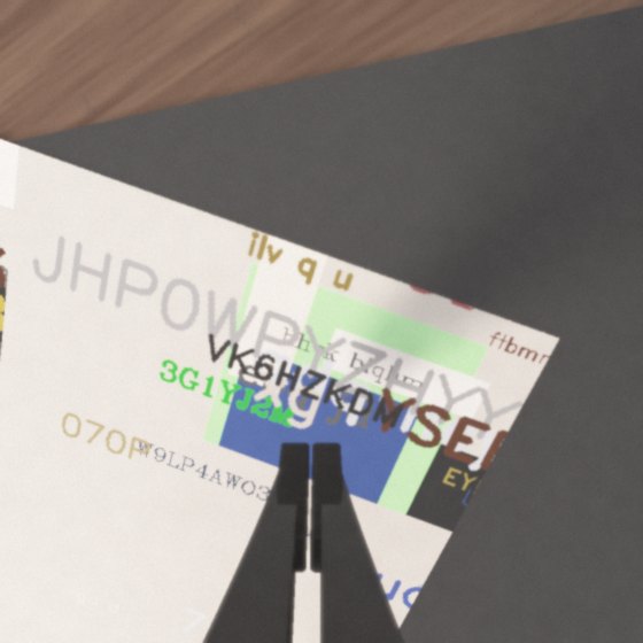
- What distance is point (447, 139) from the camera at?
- In camera coordinates, point (447, 139) has a depth of 0.1 metres.
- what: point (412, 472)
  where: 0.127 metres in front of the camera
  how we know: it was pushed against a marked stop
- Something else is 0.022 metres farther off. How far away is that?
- Going by the figure you gave, it's 0.149 metres.
